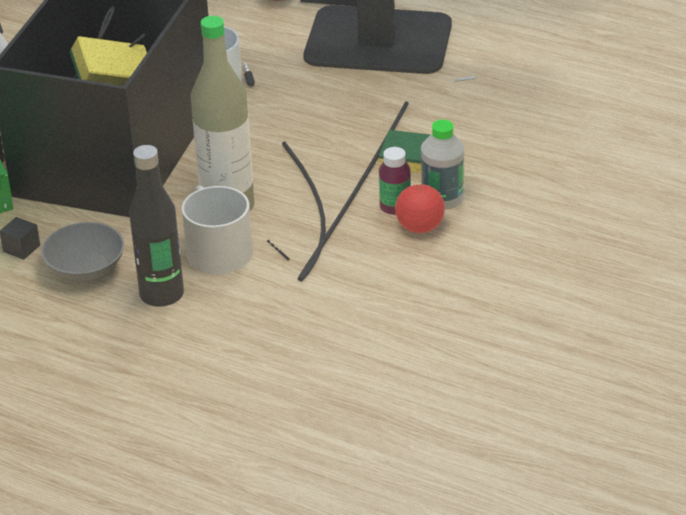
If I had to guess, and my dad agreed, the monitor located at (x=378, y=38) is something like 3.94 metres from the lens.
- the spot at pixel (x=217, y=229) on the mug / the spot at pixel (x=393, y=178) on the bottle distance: 0.27 metres
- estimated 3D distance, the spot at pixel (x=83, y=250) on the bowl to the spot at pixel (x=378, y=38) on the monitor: 0.64 metres
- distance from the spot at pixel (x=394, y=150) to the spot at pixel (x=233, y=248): 0.27 metres
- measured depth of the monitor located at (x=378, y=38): 2.99 metres
